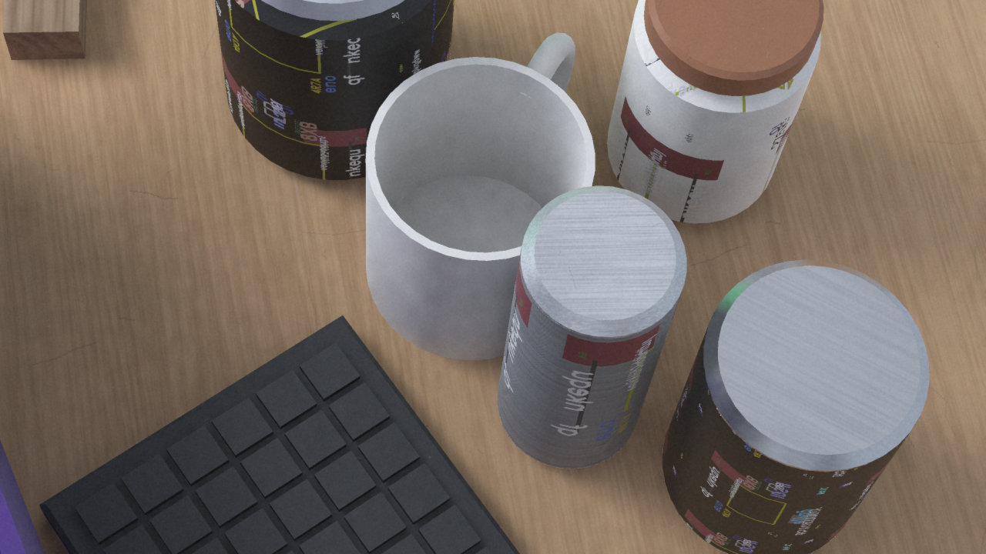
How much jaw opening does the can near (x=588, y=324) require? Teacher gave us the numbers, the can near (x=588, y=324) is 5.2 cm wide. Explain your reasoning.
Physical size ≈ 5.2 cm (from the question)
There's nothing to calculate: the width is 5.2 cm.
